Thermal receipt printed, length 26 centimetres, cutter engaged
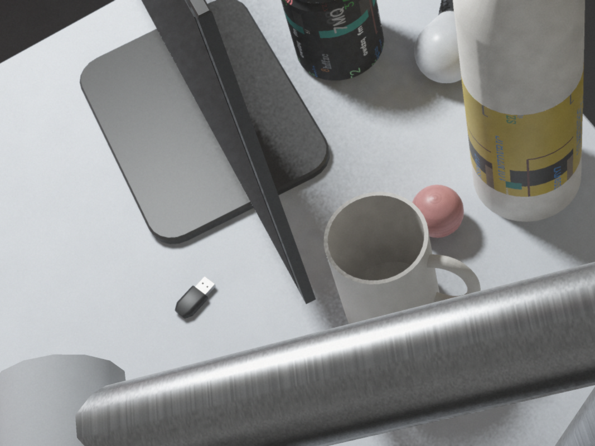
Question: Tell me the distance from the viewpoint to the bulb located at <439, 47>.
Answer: 112.1 centimetres, roughly.

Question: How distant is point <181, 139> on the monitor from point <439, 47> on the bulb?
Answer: That's roughly 23.8 centimetres.

